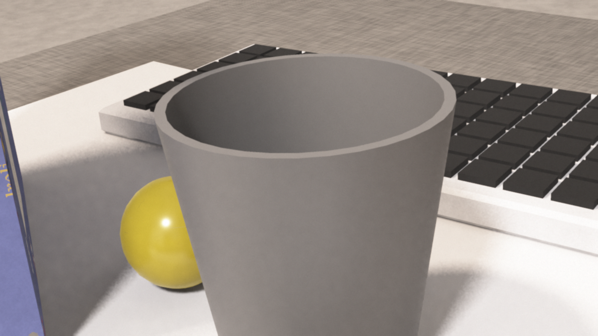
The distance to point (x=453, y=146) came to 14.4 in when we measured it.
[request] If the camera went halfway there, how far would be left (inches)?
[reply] 7.2 in
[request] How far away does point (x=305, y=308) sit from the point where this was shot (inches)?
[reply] roughly 8.4 in
